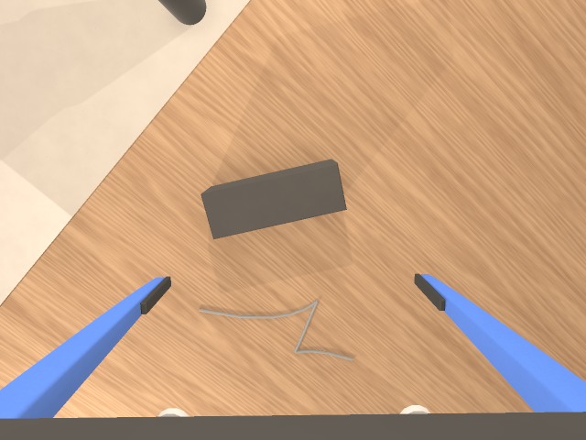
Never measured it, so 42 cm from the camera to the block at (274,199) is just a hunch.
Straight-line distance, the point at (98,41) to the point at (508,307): 111 cm.
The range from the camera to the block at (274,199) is 41 cm.
